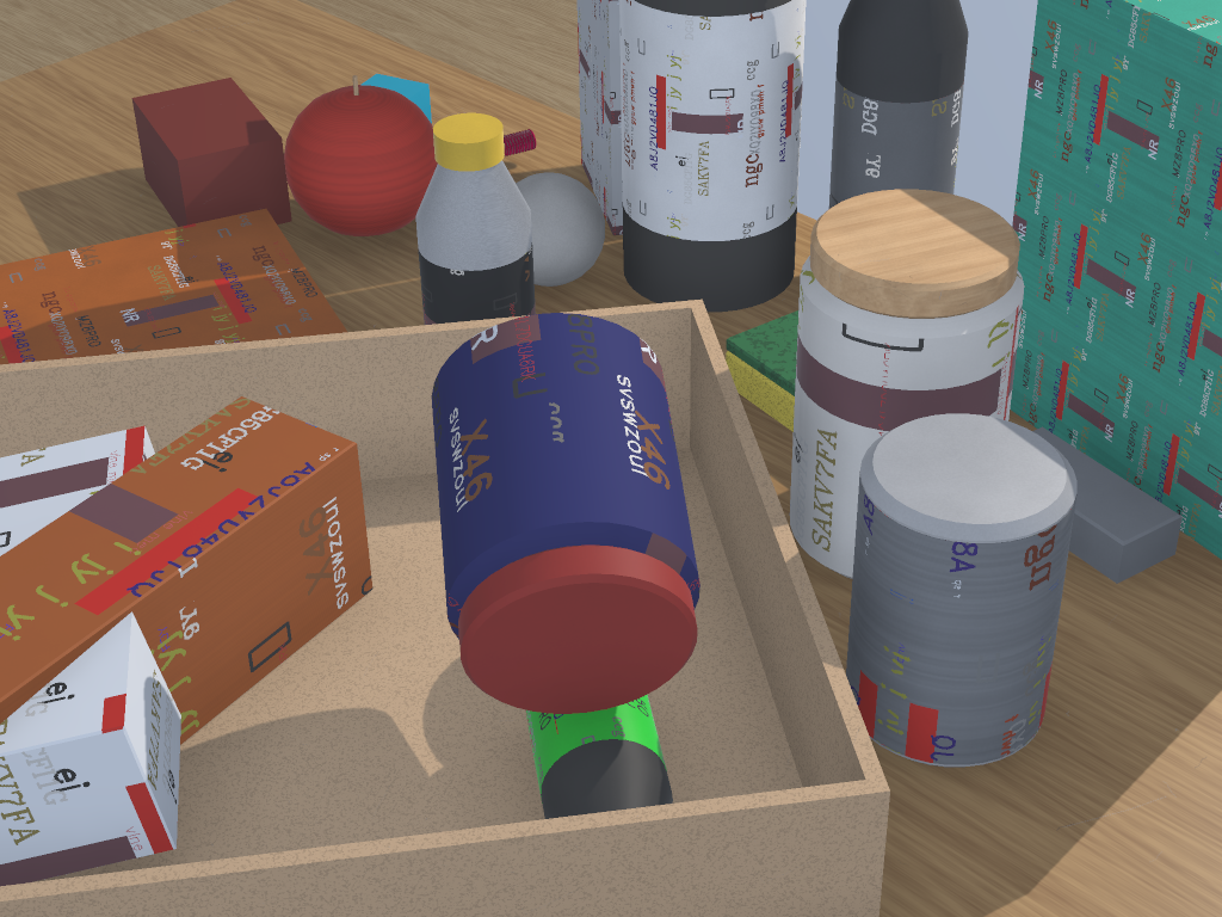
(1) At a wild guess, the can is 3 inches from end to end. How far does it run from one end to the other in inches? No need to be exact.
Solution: 5
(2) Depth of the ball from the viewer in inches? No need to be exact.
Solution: 38
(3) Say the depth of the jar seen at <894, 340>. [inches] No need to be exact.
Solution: 29
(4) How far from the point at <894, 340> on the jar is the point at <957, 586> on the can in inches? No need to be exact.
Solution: 4
